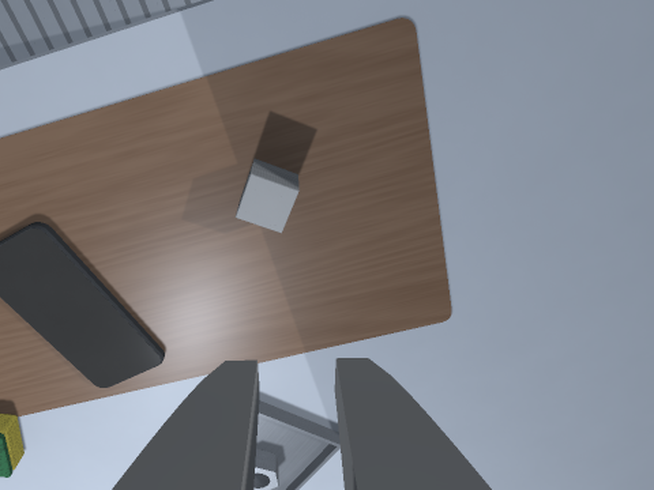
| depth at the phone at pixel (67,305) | 32 cm. |
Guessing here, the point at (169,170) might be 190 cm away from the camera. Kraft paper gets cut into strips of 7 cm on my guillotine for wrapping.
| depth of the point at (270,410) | 40 cm. |
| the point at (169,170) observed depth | 29 cm. |
